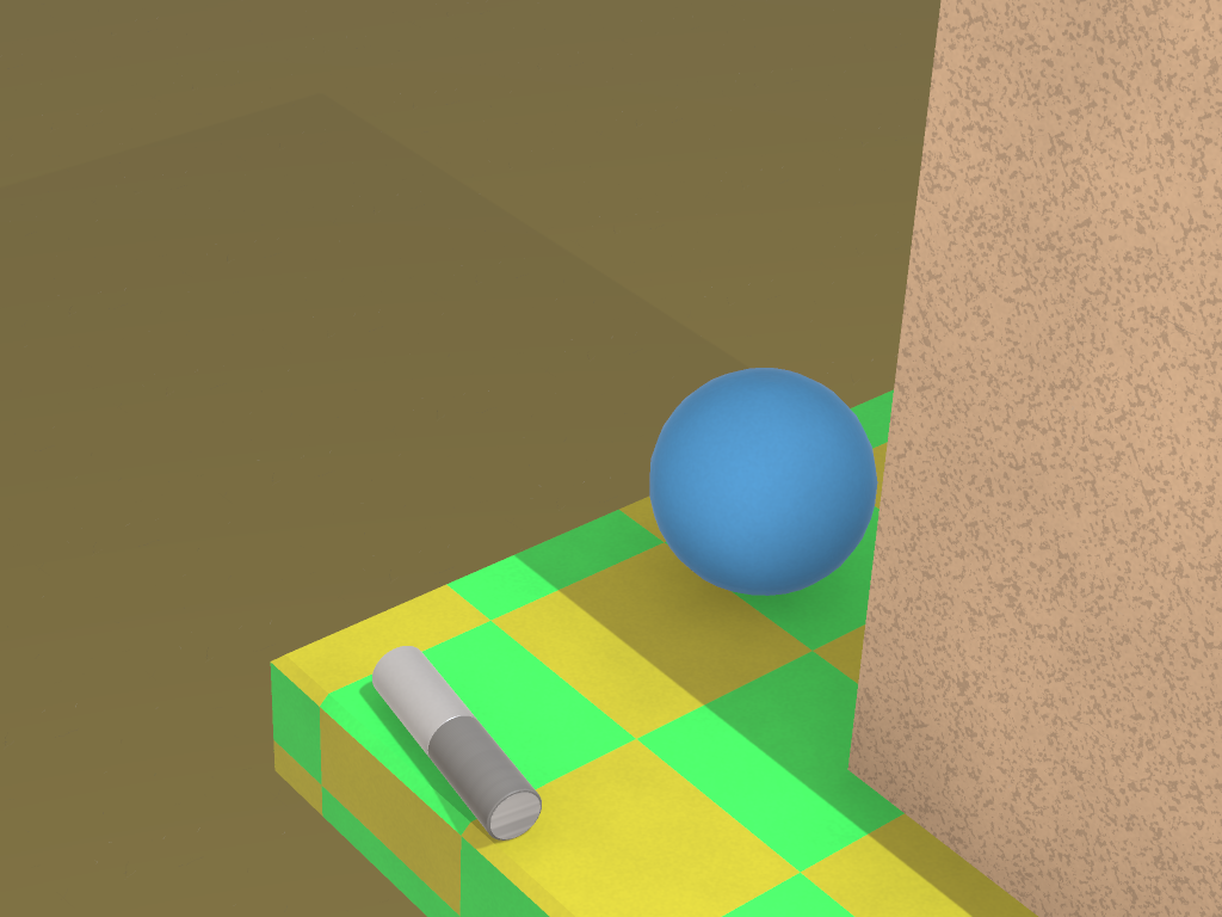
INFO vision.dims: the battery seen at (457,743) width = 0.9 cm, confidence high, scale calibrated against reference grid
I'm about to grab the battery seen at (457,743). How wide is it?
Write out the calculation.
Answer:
True size = 0.9 cm, as given
No estimate is needed, so the answer is 0.9 cm.
